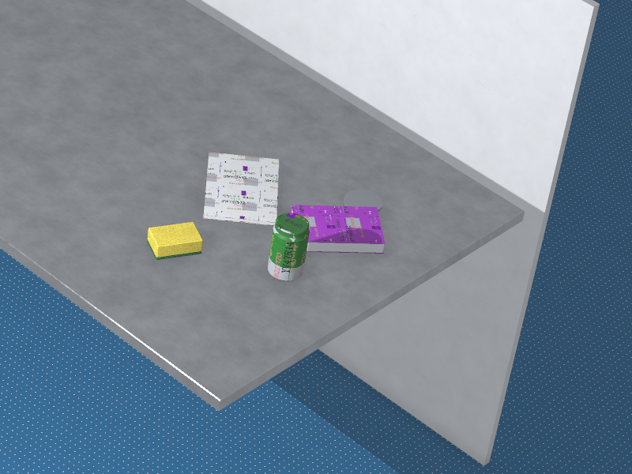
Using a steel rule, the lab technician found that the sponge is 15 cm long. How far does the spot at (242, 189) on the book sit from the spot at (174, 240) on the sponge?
~38 cm
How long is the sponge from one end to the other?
15 cm
